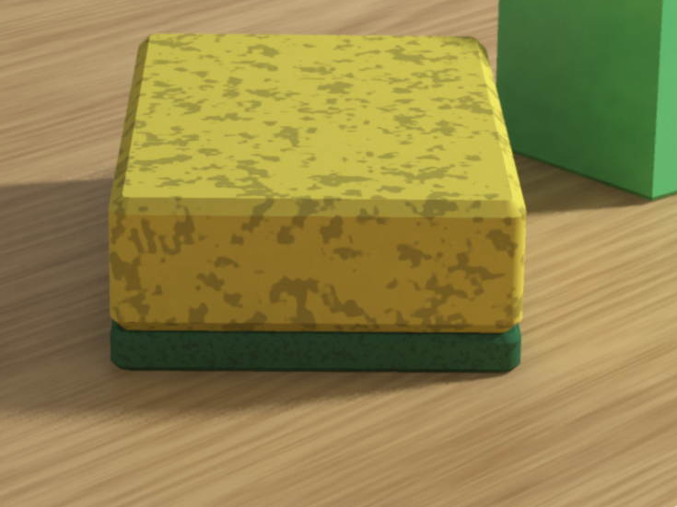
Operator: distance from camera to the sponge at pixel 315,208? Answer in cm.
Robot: 40.4
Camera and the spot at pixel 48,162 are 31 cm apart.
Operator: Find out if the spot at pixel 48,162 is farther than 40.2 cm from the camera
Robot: no
